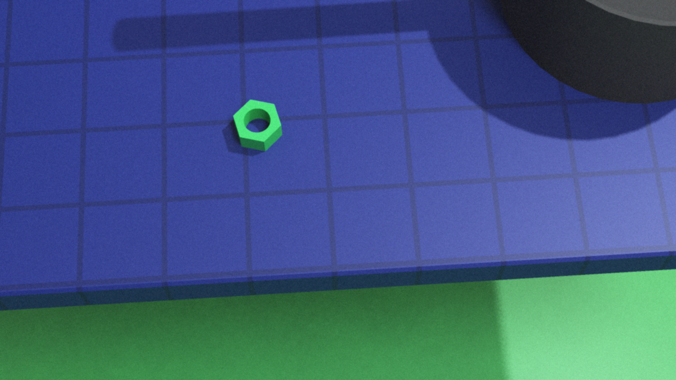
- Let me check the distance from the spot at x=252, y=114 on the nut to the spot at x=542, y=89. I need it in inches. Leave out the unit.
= 7.1
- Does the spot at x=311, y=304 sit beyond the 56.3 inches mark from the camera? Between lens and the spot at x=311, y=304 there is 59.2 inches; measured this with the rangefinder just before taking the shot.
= yep
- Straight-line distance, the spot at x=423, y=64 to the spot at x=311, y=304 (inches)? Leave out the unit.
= 30.2
